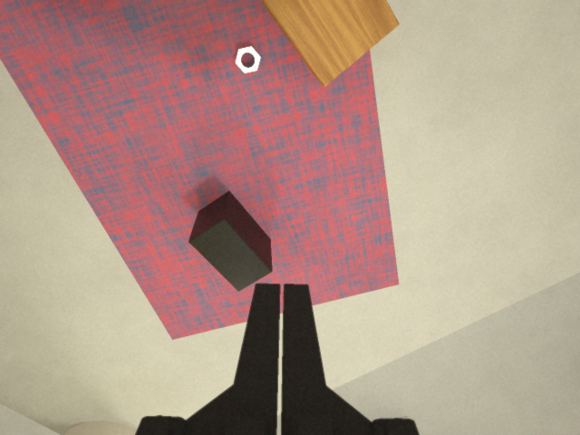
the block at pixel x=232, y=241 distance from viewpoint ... 8.6 in.
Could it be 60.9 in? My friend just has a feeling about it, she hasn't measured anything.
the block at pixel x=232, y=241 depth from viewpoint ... 8.6 in.
